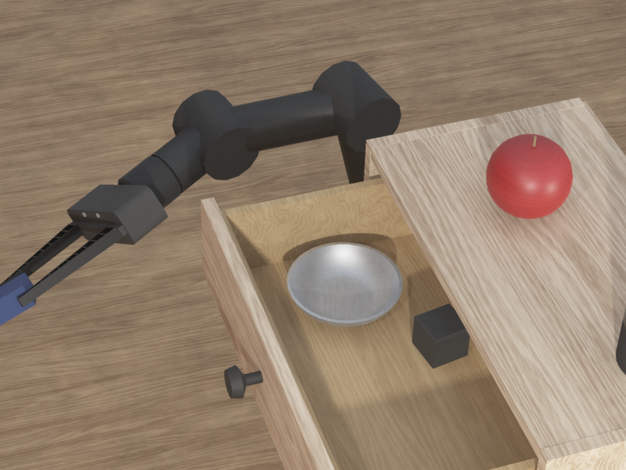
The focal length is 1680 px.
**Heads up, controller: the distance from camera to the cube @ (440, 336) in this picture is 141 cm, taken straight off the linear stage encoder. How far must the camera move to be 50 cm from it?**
91 cm

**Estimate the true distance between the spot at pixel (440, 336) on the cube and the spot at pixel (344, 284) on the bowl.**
12 cm

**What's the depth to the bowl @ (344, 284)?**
150 cm

